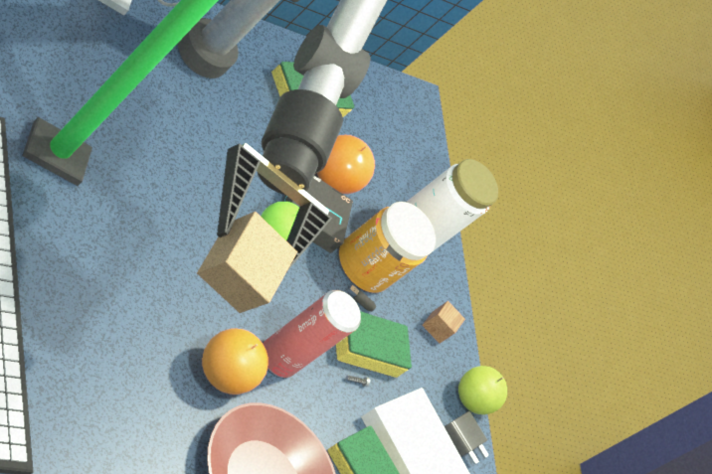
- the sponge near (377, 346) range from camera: 2.06 metres
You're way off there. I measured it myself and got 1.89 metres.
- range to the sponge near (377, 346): 1.89 metres
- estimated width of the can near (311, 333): 0.05 metres
